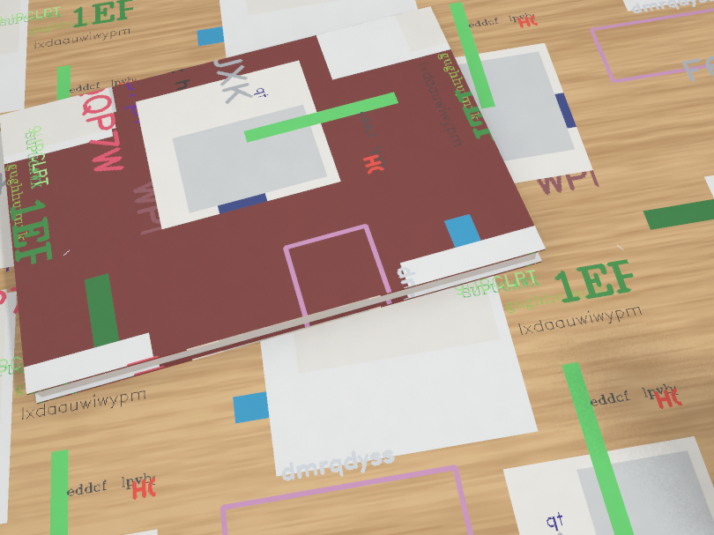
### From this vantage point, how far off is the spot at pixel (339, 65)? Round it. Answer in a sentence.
I'd say 0.33 m.

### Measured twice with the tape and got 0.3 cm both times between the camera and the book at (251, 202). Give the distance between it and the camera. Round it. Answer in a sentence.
That 0.3 cm doesn't fit this picture. I'd estimate 0.3 m.

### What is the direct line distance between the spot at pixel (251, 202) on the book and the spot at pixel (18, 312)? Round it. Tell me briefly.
About 0.09 m, straight-line.

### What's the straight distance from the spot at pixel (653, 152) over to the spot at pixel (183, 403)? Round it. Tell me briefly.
0.19 m or so.

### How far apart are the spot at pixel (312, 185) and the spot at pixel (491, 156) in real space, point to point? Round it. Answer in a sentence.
That's roughly 0.07 m.

